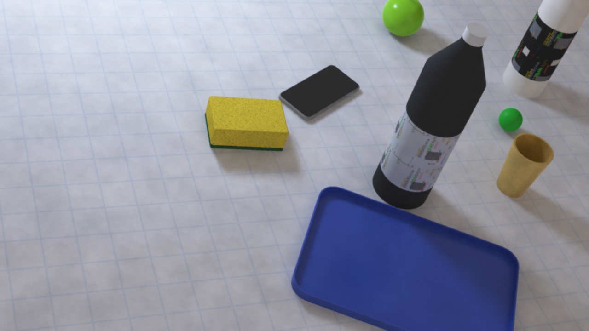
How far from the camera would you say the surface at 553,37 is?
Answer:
1.58 meters
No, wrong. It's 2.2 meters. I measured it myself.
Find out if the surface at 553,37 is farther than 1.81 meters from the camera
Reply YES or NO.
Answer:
YES
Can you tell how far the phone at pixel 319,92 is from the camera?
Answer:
2.13 meters
